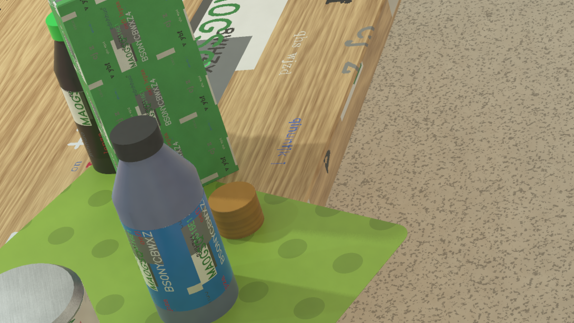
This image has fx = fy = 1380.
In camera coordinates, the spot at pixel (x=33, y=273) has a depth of 78.2 centimeters.
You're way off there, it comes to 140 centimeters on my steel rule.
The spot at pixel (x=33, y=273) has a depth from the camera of 140 centimeters.
